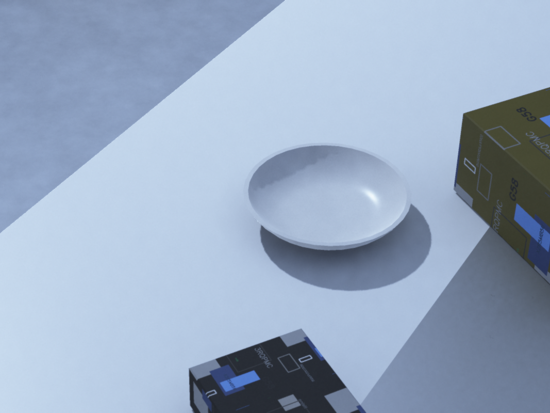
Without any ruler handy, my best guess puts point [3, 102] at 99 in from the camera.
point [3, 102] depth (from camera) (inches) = 86.5
